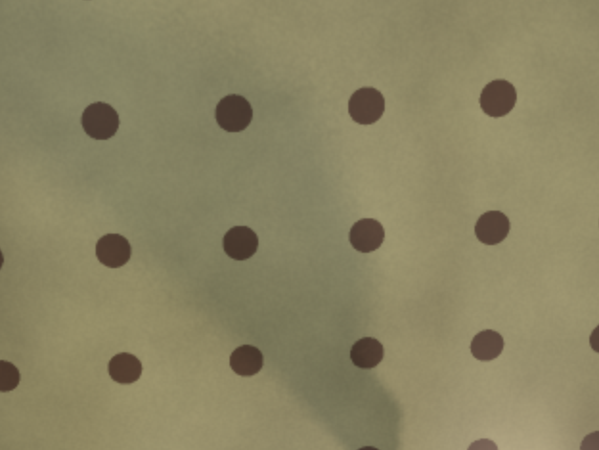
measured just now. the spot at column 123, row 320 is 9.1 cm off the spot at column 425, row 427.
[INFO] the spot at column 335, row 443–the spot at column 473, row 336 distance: 4.9 cm
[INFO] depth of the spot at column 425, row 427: 18.3 cm
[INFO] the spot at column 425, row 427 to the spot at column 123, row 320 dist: 9.1 cm
